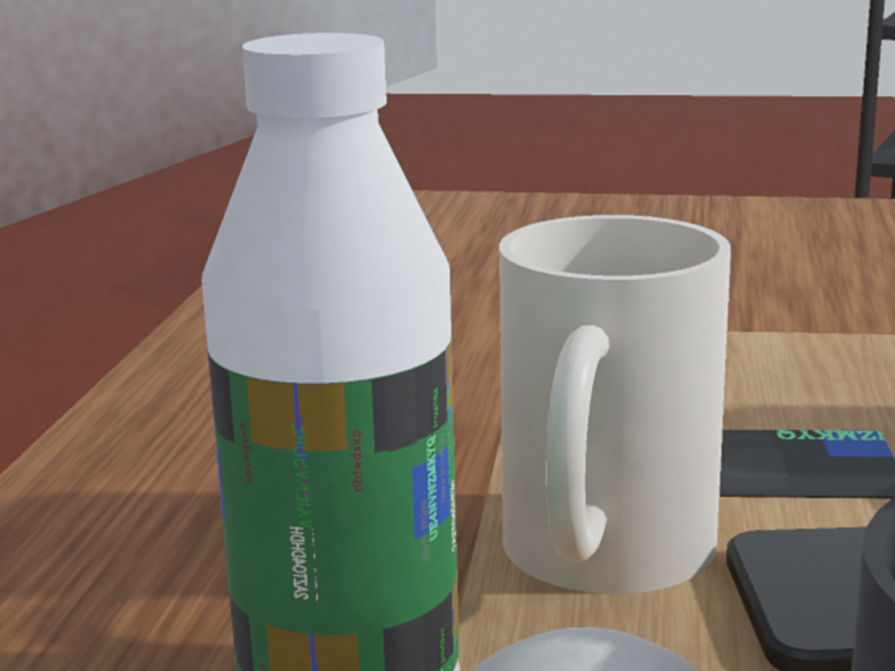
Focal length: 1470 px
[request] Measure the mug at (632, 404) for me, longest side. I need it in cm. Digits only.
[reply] 11.4
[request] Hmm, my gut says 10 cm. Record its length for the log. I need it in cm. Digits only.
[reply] 11.4
